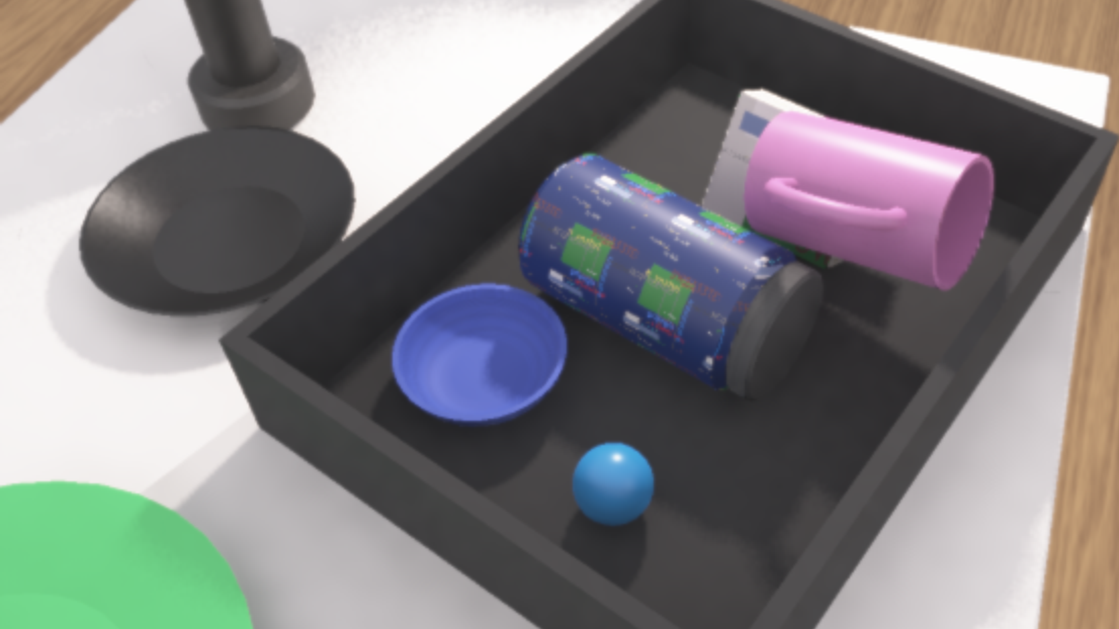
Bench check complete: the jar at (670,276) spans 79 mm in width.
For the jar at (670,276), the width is 79 mm.
